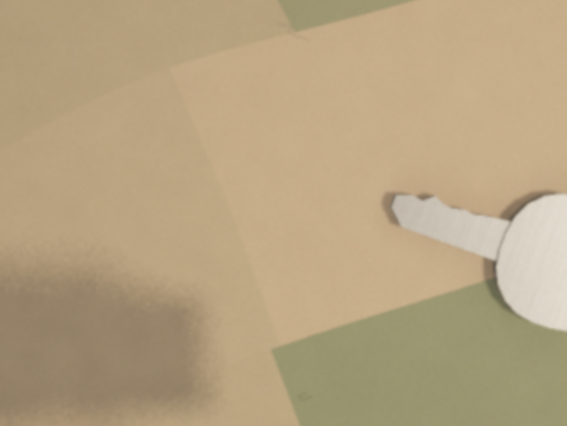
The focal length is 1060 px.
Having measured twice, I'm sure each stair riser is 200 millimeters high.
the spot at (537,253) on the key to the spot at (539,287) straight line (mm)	6
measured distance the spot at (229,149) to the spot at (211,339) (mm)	36
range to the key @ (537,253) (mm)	197
